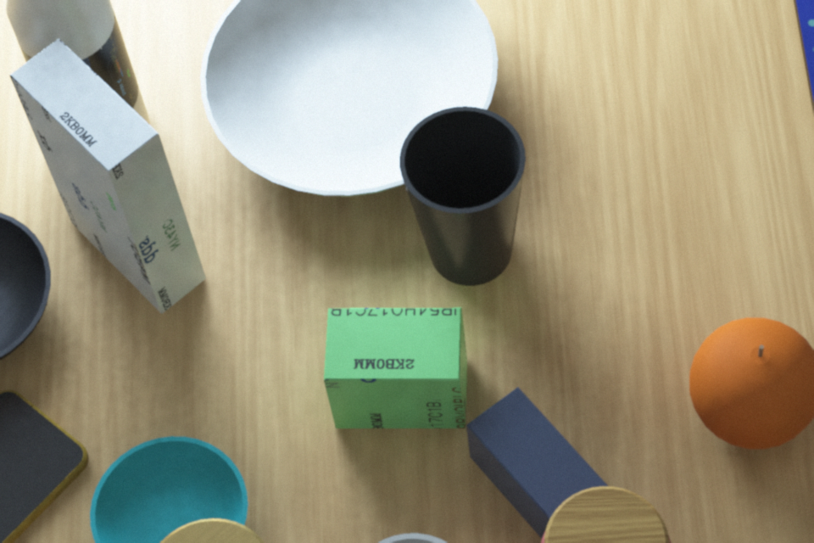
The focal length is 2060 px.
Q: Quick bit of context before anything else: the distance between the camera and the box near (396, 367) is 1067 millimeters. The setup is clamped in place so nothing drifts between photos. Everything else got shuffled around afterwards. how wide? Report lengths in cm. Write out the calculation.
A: Distance from the camera ≈ 106.7 cm (from the question)
Edges: (325, 368), (466, 368)
Apparent size = 466 - 325 = 141 px
Actual size = distance from the camera * apparent size / focal length = 106.7 * 141 / 2060 = 7.3 cm
